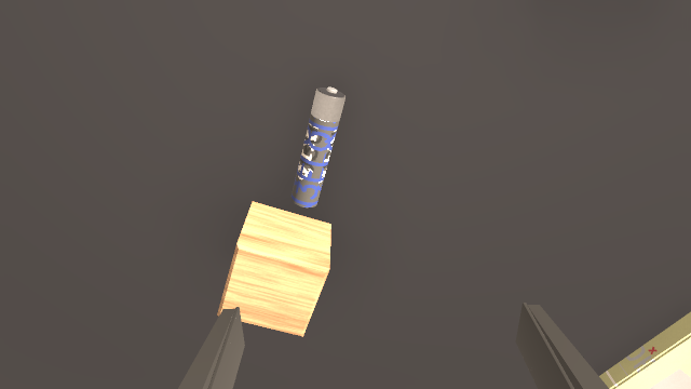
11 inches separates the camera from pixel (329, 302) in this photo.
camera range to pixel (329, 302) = 11 inches
